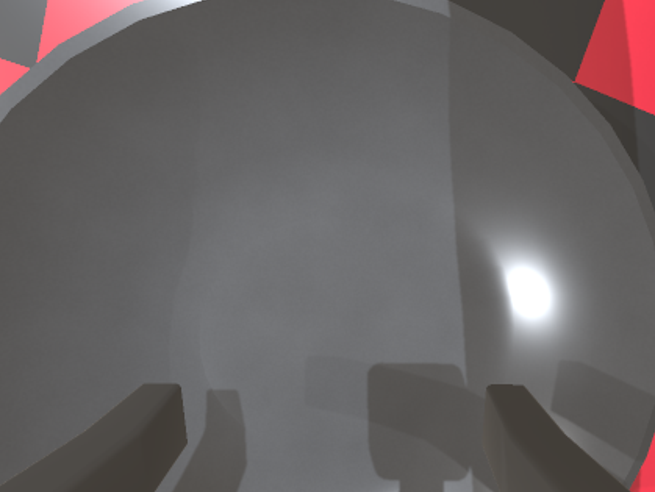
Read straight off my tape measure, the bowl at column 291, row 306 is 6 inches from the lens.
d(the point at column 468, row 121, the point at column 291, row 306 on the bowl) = 3.2 inches
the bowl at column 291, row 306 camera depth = 6 inches
